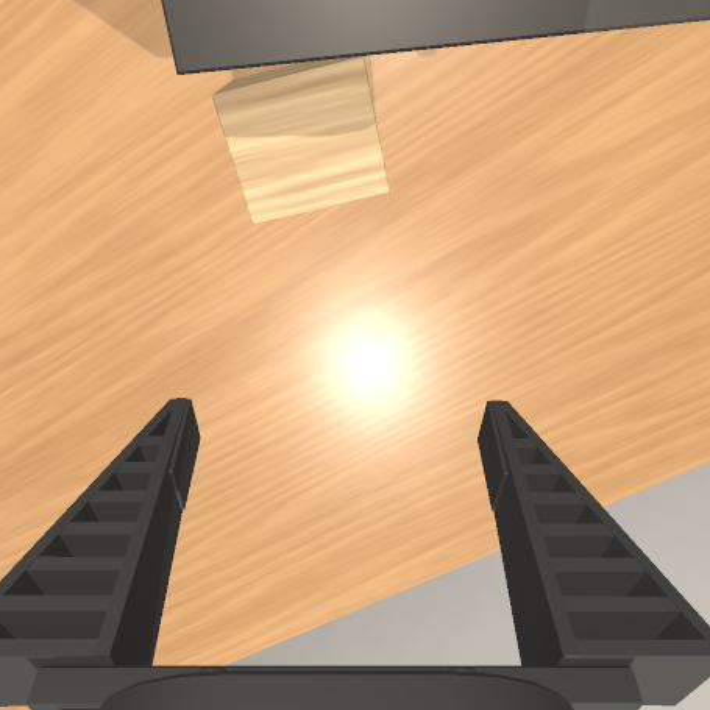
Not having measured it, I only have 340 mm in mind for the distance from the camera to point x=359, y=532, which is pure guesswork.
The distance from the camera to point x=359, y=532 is 301 mm.
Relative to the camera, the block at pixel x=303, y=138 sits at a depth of 164 mm.
